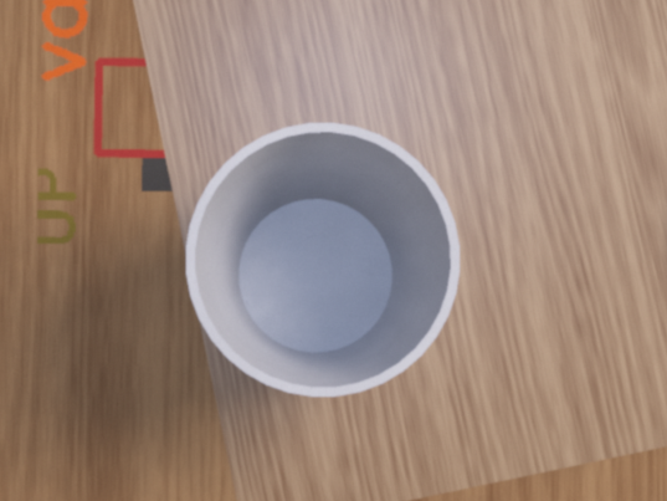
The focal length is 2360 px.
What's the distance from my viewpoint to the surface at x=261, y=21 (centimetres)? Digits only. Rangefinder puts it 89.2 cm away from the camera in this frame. 89.2
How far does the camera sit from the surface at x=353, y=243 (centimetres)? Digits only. 88.4
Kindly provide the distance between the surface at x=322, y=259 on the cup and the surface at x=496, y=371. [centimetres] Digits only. 7.7
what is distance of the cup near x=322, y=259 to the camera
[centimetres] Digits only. 88.3
